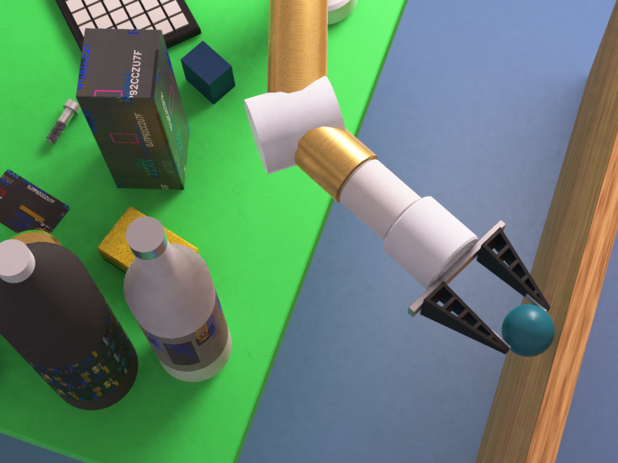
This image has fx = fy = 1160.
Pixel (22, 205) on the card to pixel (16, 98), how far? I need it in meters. 0.131 m
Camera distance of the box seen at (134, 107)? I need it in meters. 1.075 m
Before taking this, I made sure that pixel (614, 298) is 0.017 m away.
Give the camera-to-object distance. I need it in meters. About 1.847 m, going by the photo. Is 0.017 m a typo?
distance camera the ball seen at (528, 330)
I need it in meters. 0.859 m
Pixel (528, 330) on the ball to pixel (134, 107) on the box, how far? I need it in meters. 0.432 m
